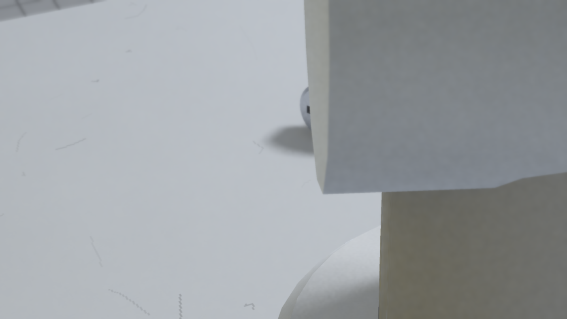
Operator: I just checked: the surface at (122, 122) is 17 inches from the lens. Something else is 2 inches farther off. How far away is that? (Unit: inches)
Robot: 19
